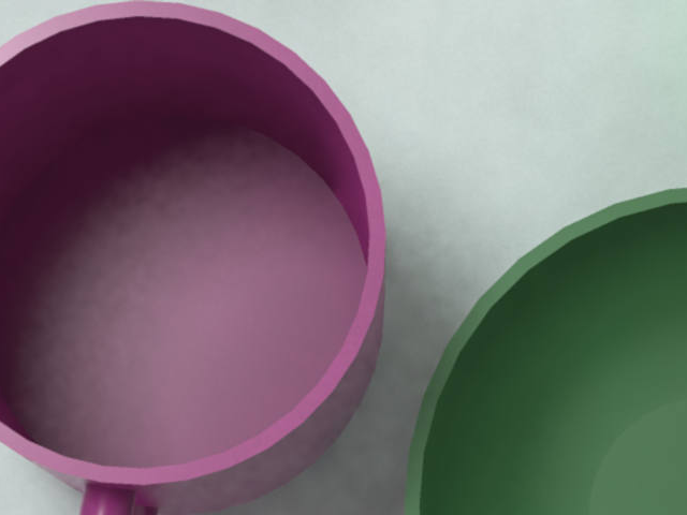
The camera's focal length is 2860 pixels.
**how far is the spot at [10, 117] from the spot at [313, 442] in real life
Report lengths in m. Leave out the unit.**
0.09

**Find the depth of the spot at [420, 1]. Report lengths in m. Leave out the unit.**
0.637

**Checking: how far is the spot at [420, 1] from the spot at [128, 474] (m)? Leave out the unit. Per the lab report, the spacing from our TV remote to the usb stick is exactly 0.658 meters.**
0.16

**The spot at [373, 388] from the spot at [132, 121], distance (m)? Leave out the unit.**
0.079

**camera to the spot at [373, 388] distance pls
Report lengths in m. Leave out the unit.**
0.624

